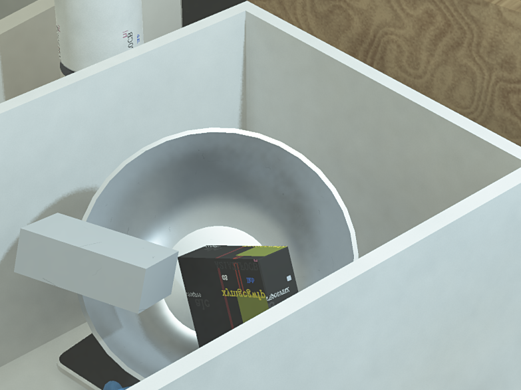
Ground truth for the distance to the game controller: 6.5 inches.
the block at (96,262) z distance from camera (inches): 37.1
